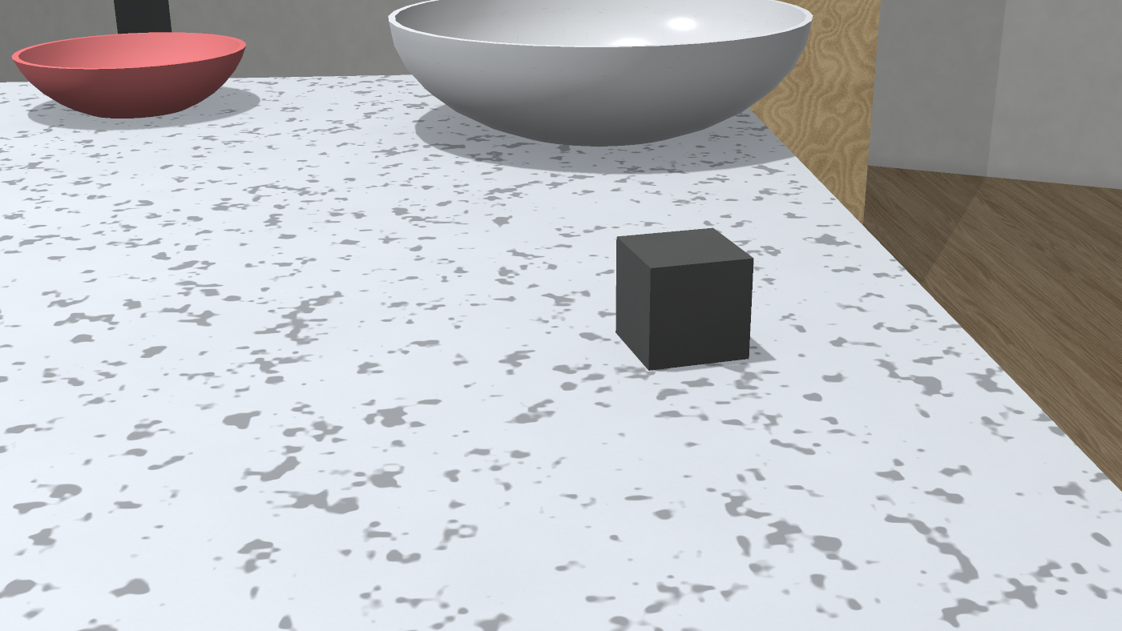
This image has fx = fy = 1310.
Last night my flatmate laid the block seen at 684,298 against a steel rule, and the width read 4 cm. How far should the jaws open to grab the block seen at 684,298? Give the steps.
True size = 4.0 cm (your figure)
Answer: 4.0 cm
